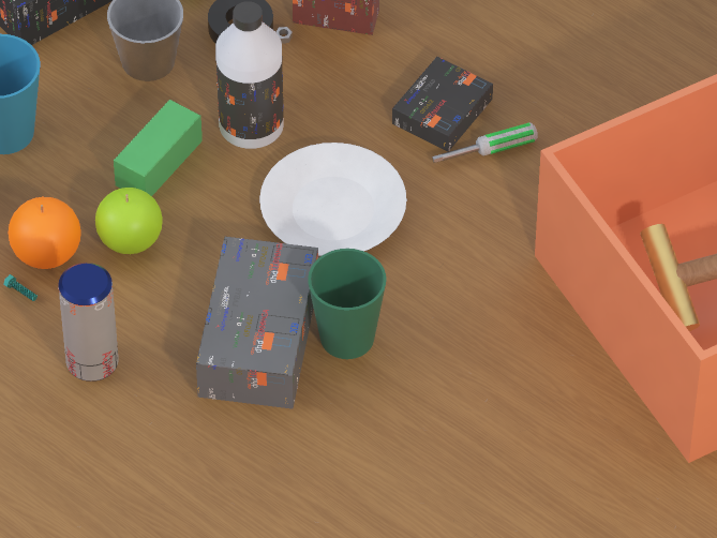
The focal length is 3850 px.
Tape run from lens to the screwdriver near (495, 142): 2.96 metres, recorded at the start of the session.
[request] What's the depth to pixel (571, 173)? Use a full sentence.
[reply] The range from the camera to pixel (571, 173) is 2.84 metres.
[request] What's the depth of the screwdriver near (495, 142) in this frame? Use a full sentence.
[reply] Measured from the camera, the screwdriver near (495, 142) is 2.96 metres away.
